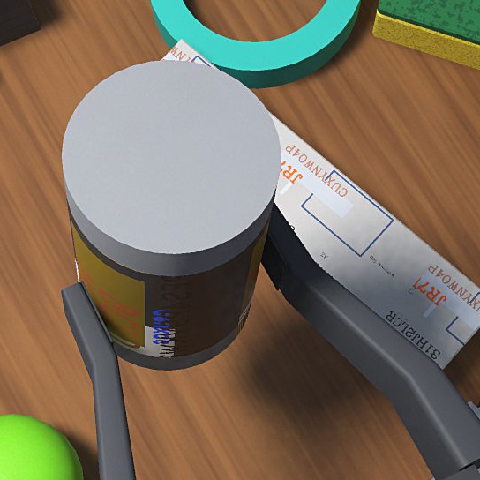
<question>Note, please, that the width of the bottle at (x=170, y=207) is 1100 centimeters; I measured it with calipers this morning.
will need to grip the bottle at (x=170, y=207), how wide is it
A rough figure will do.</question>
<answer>Roughly 6 centimeters. The 1100 centimeters figure must have the wrong number or unit.</answer>
